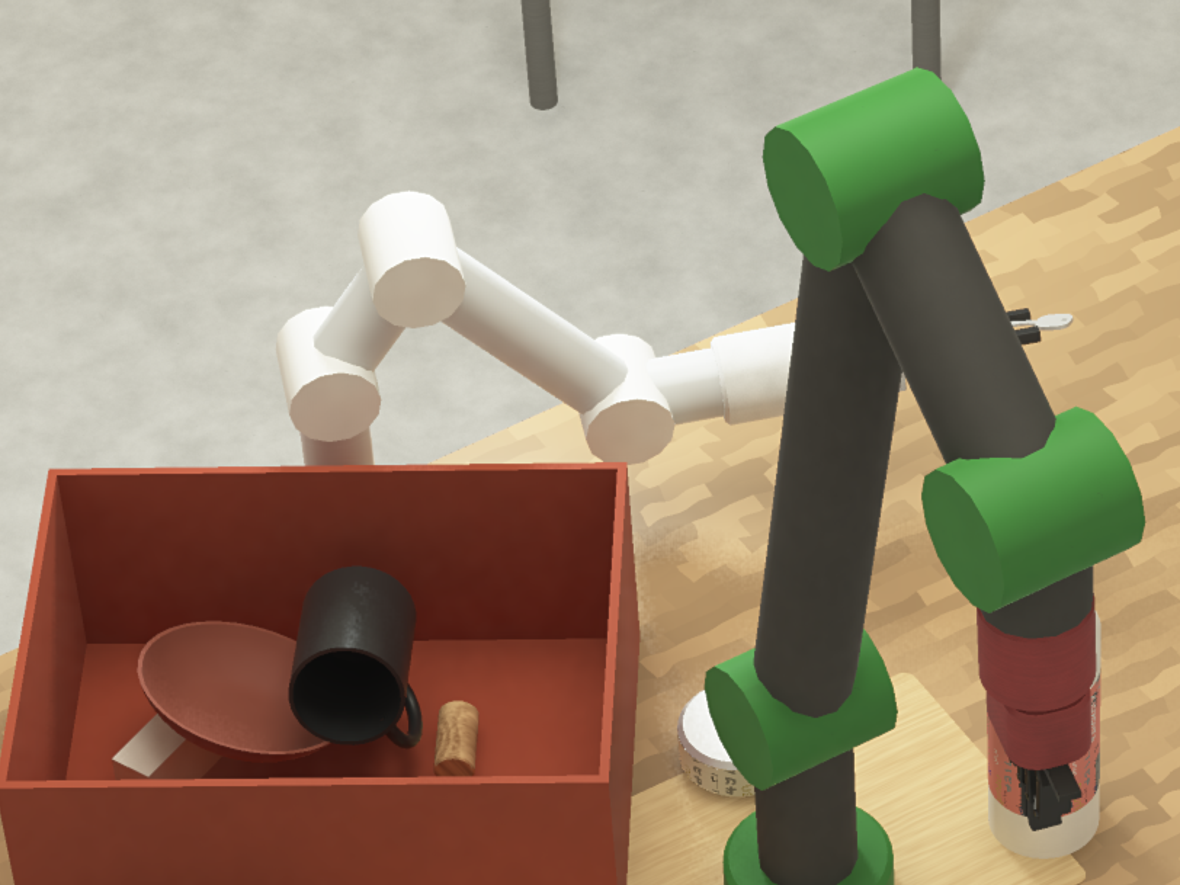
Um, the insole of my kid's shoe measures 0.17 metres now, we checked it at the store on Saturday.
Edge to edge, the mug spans 0.08 metres.
